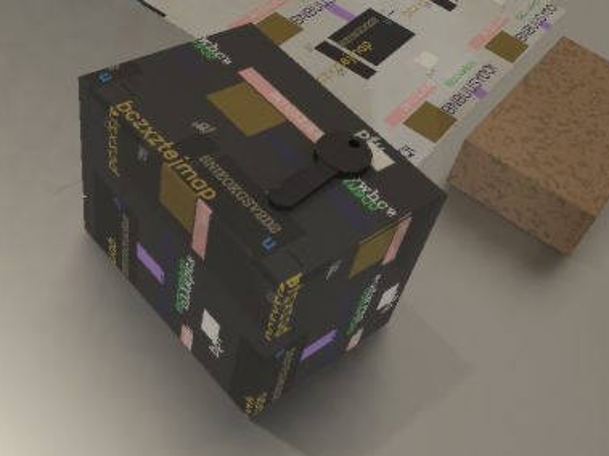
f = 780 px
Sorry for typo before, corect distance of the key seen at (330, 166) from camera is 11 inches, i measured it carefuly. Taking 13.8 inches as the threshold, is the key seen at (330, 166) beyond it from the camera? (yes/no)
No
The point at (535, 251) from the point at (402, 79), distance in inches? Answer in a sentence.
A string stretched from the point at (535, 251) to the point at (402, 79) would measure 5.6 inches.
